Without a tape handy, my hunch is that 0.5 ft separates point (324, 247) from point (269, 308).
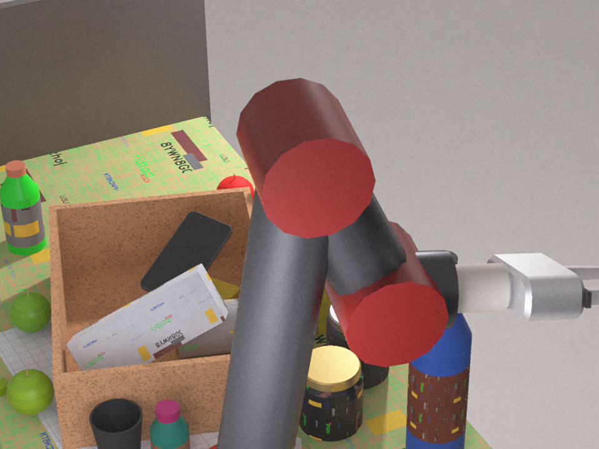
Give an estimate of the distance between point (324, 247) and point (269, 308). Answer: 0.3 ft
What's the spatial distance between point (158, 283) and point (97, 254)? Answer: 0.7 ft
